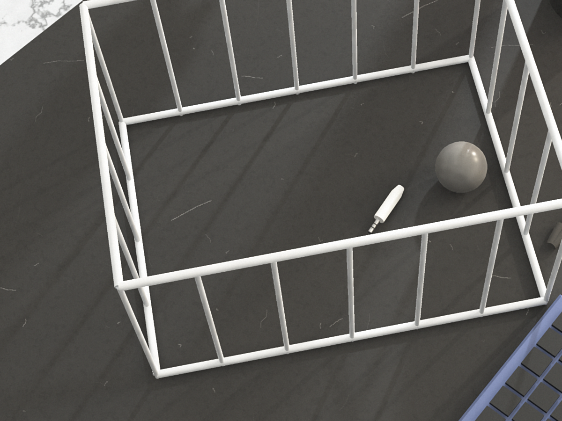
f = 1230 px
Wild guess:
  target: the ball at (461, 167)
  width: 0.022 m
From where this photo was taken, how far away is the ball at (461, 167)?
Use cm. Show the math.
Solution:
True span ≈ 3.9 cm
Opposite edges: (442, 185), (479, 149)
Apparent span = √((479 - 442)² + (185 - 149)²) = 52 px
Distance from the camera = focal length · true span / apparent span = 1230 · 3.9 / 52 = 92.2 cm
